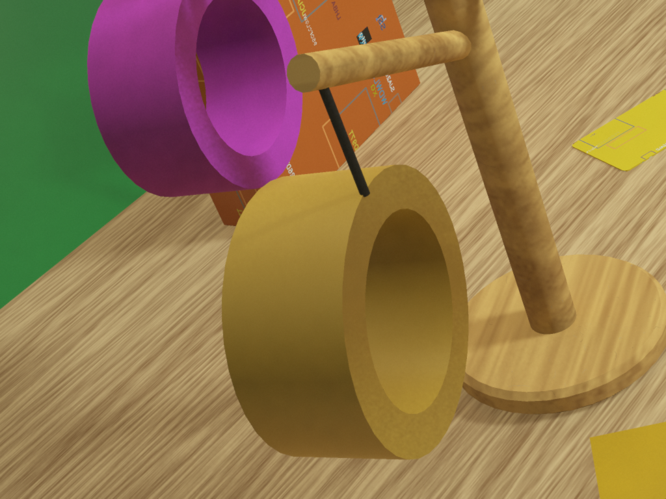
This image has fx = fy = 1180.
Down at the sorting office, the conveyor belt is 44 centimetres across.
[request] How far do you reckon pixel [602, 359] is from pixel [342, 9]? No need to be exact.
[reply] Looks like 35 centimetres.
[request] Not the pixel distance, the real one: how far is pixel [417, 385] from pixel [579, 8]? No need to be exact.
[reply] Roughly 50 centimetres in a straight line.
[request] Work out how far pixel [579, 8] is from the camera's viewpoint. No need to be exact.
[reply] 88 centimetres.
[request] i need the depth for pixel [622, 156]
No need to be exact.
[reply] Depth: 69 centimetres.
